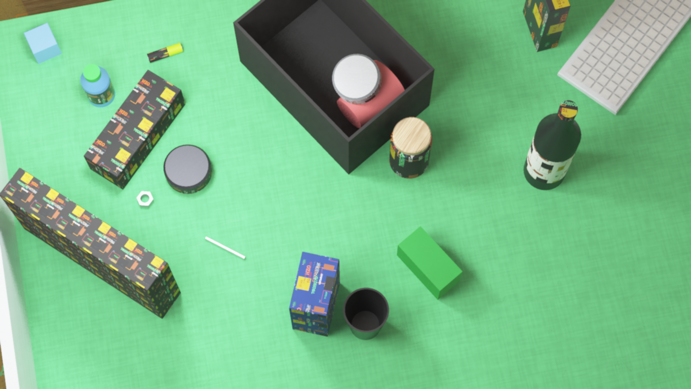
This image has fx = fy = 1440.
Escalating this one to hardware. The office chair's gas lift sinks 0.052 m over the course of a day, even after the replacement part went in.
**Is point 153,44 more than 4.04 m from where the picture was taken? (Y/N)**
N

